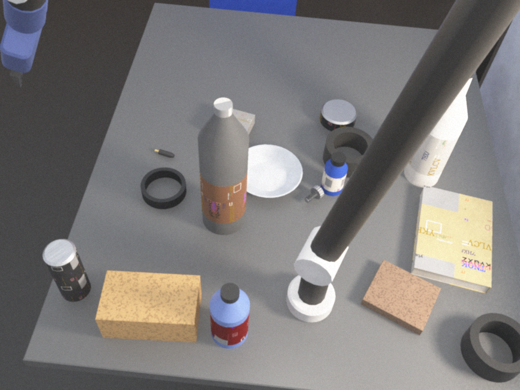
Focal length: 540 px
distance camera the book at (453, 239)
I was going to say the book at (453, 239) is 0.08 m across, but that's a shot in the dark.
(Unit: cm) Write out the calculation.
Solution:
Actual size ≈ 14.9 cm
Opposite edges: (415, 234), (491, 243)
Size in pixels = sqrt((491 - 415)^2 + (243 - 234)^2) = 77 px
Depth = focal length * actual size / size in pixels = 540 * 14.9 / 77 = 104.5 cm
